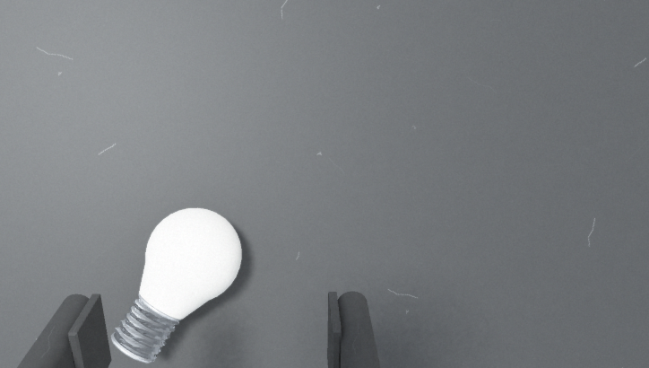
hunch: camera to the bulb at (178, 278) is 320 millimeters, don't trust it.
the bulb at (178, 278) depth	252 millimeters
